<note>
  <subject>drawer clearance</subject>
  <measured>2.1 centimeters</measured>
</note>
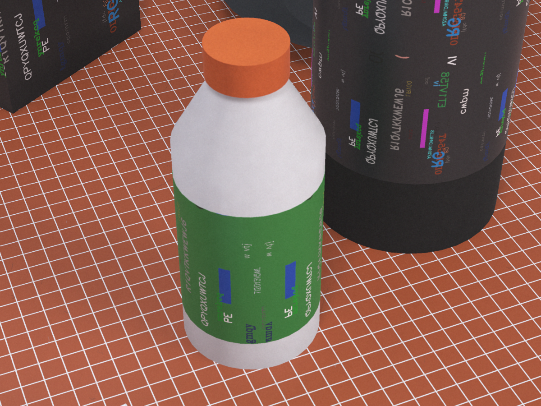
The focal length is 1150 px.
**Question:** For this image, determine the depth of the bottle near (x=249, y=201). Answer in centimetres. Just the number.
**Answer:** 40

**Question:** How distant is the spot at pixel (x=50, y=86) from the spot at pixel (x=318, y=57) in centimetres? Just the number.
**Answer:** 18.5

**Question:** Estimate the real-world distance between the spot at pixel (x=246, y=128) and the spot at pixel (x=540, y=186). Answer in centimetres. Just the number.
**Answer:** 20.4

